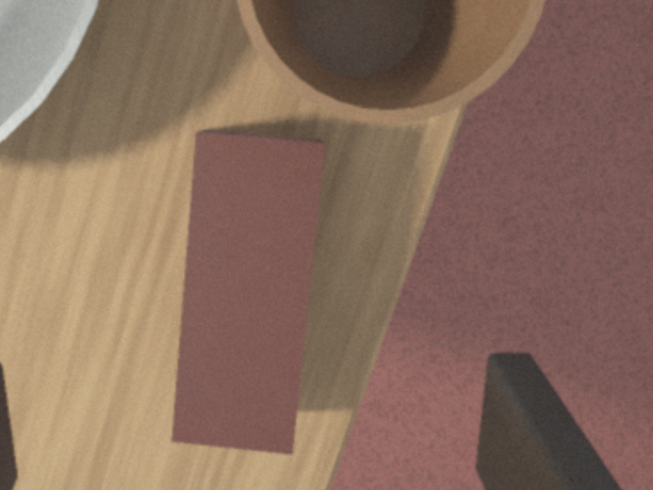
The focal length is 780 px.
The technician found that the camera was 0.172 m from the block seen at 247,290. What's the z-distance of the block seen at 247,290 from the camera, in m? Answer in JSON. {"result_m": 0.172}
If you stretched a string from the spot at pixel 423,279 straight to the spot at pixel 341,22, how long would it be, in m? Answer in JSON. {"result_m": 0.628}
